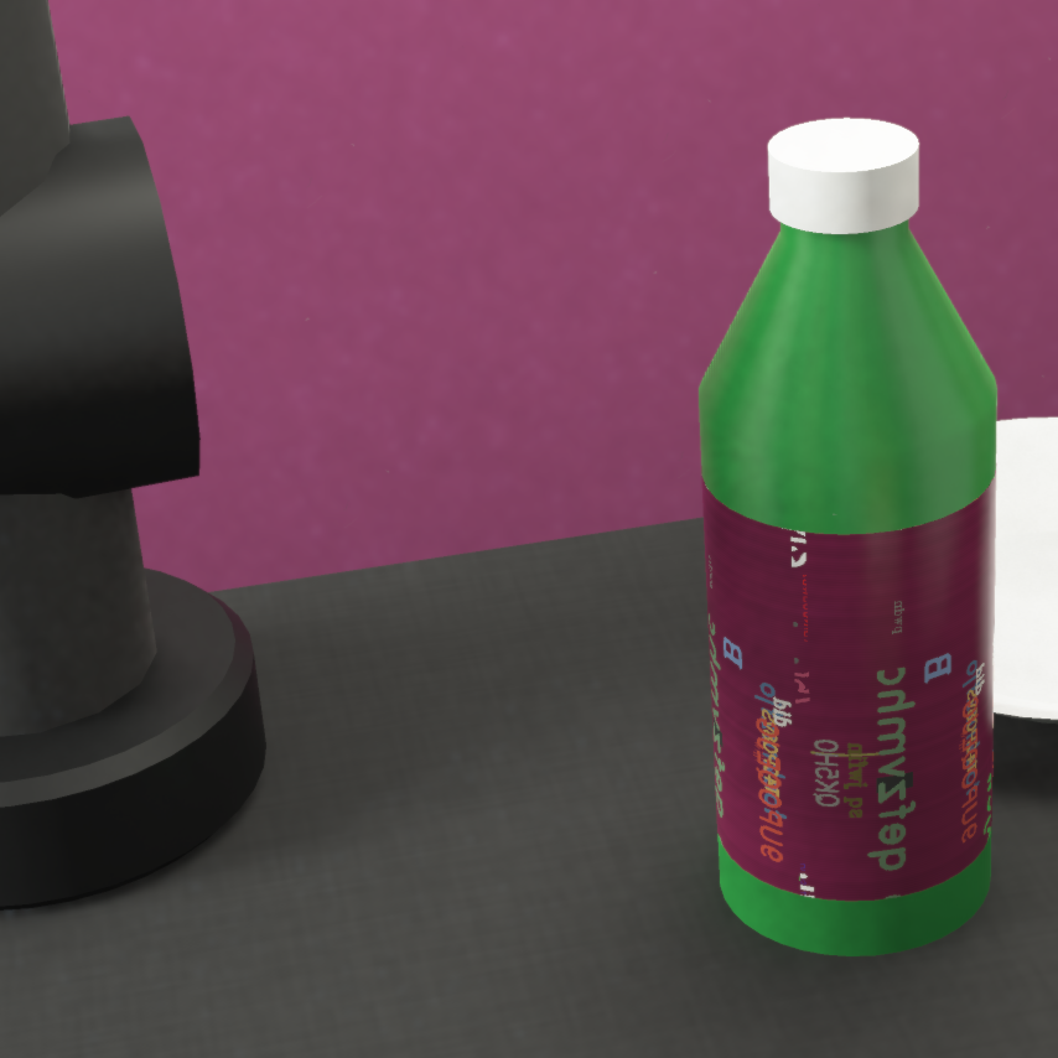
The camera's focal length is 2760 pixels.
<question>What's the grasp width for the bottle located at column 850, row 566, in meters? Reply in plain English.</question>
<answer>My estimate is 0.061 metres.</answer>
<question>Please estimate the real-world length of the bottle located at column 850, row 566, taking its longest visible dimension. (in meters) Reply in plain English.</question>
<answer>Estimated 0.183 metres.</answer>
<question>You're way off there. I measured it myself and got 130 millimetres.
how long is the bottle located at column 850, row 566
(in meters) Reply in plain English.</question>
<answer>0.13 metres.</answer>
